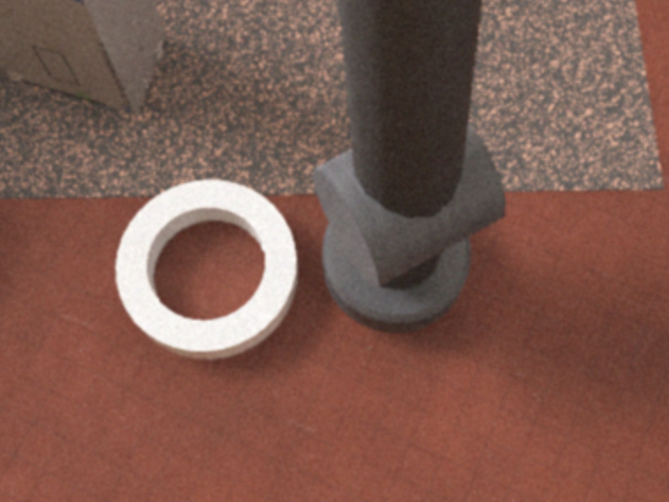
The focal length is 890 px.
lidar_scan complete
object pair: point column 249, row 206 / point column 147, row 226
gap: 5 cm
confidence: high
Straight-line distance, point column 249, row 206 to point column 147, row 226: 5 cm.
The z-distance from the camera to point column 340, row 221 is 35.1 cm.
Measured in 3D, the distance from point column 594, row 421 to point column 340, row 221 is 16.3 cm.
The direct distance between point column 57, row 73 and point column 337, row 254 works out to 17.2 cm.
